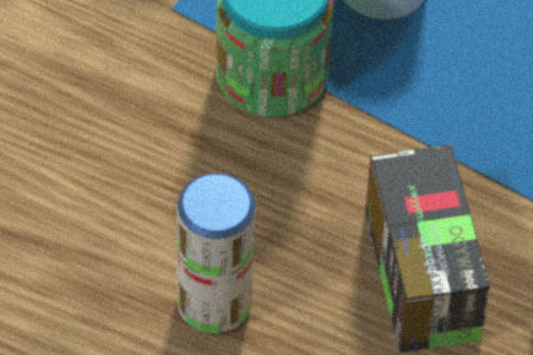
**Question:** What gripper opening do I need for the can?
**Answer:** 0.05 m

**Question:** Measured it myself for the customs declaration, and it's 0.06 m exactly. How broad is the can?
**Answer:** 0.06 m

